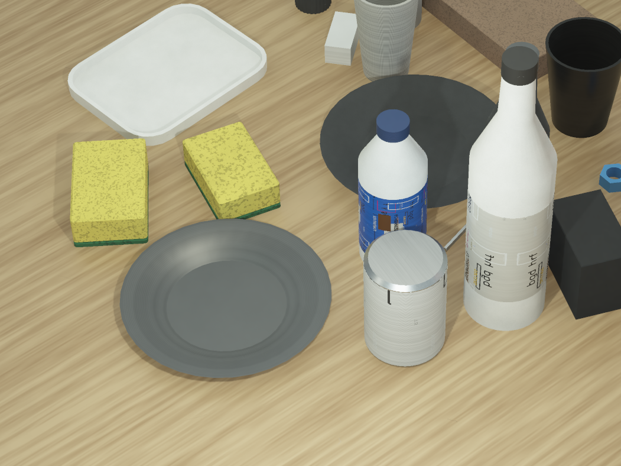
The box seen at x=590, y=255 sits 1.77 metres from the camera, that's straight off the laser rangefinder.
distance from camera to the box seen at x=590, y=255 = 1.77 metres
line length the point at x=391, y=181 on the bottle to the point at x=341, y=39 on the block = 0.33 metres
